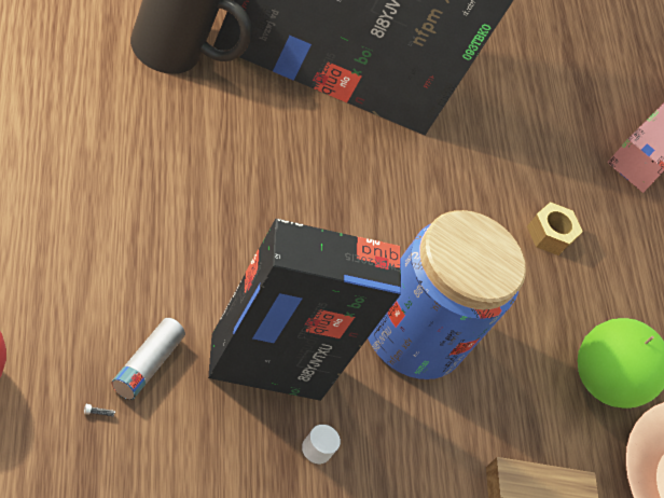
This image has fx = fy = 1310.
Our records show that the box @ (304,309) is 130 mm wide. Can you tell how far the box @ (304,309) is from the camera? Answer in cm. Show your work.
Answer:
Physical span = 13.0 cm (given)
Edge pixels: (233, 296), (374, 327)
Span in the image = sqrt((374 - 233)^2 + (327 - 296)^2) = 144 px
Depth = focal length * physical span / span in the image = 1310 * 13.0 / 144 = 118.3 cm
